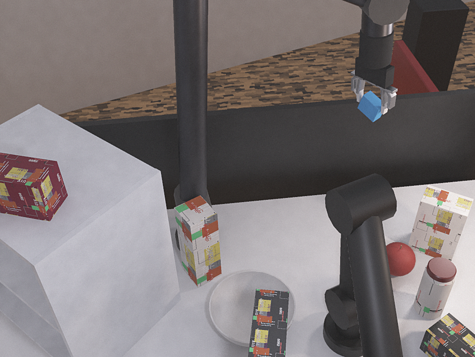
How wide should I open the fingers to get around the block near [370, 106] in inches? 2.2 inches
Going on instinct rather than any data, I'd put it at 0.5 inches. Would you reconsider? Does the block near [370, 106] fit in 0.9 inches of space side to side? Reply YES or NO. NO
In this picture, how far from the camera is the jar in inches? 42.7 inches
